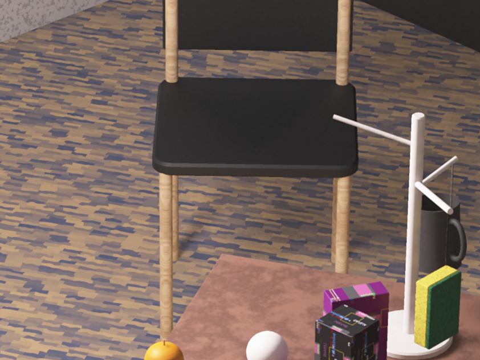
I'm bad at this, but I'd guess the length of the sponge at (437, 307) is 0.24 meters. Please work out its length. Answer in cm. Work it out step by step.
Depth ~ 468.2 cm
Edges: (435, 345), (439, 269)
Size in the image = sqrt((439 - 435)**2 + (345 - 269)**2) = 76 px
Focal length ~ 3020 px
Actual size = depth * size in the image / focal length = 468.2 * 76 / 3020 = 11.8 cm
